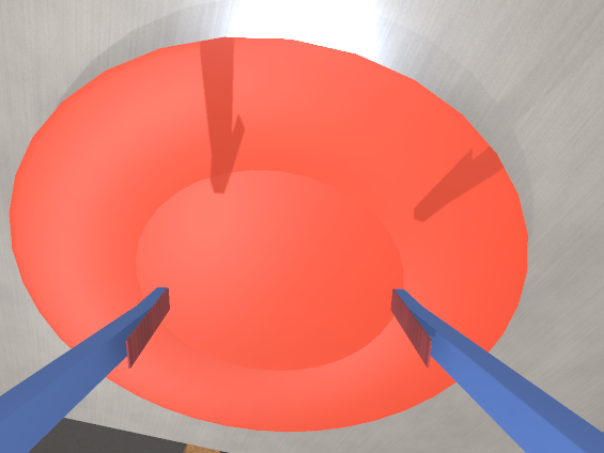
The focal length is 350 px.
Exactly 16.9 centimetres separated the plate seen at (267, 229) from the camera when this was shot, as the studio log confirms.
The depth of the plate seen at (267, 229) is 16.9 centimetres.
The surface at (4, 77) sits 13.7 centimetres from the camera.
